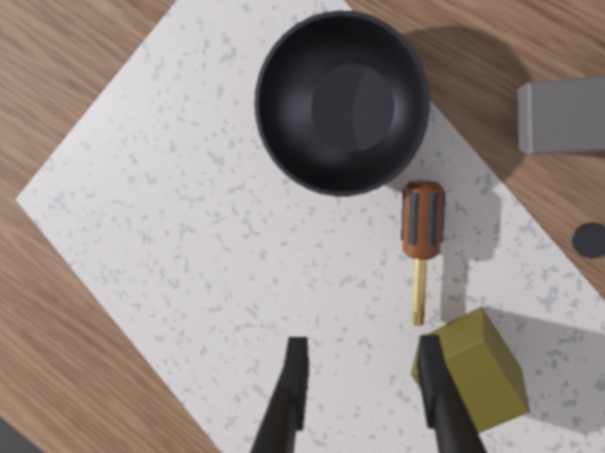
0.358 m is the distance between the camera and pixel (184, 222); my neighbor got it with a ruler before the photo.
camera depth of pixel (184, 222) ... 0.358 m
